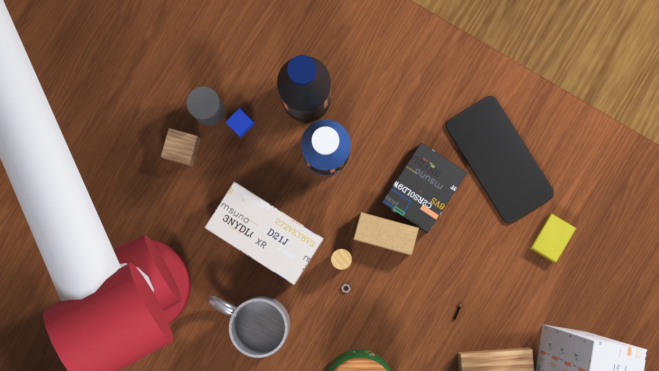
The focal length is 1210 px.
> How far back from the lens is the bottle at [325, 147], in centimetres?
It's about 132 centimetres away.
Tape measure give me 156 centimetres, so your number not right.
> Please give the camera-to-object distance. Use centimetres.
It's 156 centimetres away.
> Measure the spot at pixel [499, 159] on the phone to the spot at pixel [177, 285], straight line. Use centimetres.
49 centimetres
